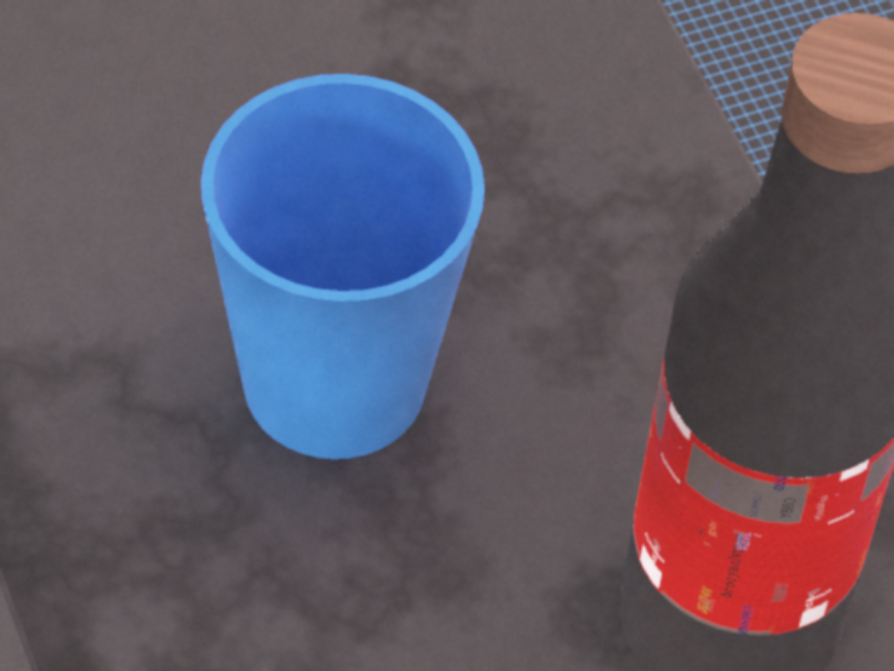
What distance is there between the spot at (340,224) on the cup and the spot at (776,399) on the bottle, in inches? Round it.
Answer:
7
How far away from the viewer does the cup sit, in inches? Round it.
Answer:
37
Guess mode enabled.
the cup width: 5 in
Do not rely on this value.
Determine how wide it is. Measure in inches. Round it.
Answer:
3
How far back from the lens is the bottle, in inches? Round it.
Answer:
31
